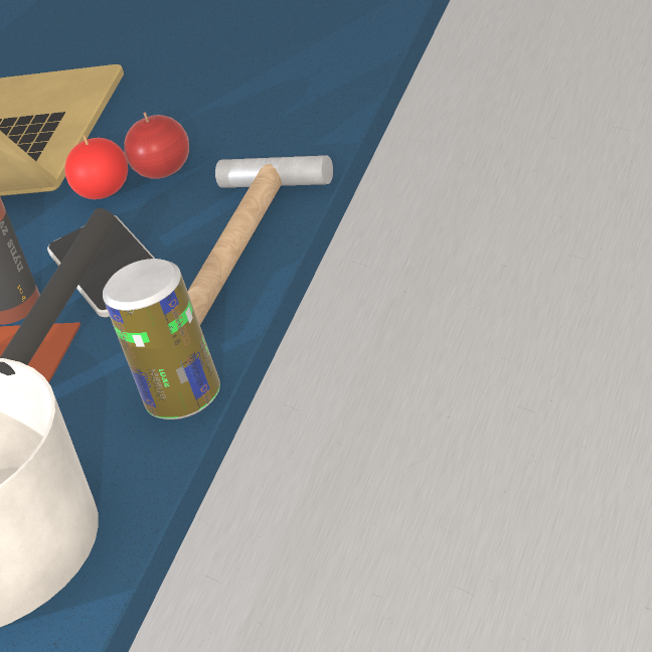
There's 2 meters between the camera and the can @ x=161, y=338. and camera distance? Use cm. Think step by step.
Depth ≈ 200.0 cm (as stated)
No estimate is needed, so the answer is 200.0 cm.
